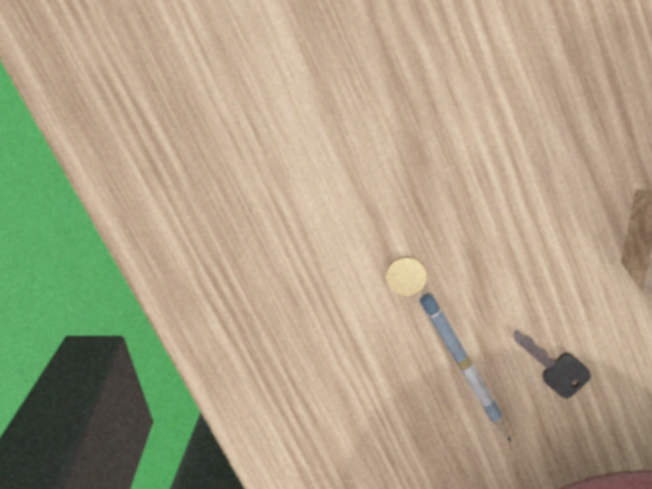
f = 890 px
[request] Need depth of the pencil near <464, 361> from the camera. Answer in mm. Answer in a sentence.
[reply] The pencil near <464, 361> sits about 432 millimetres away.
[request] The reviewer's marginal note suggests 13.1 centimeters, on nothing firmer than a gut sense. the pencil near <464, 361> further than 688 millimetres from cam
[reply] No
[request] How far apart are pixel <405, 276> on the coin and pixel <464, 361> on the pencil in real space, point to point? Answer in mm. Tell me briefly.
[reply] Somewhere around 52 millimetres.
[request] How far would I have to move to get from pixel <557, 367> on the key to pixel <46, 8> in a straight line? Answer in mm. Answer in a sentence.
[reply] It's about 287 millimetres.
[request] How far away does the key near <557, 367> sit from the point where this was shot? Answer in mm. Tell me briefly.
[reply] Looks like 433 millimetres.
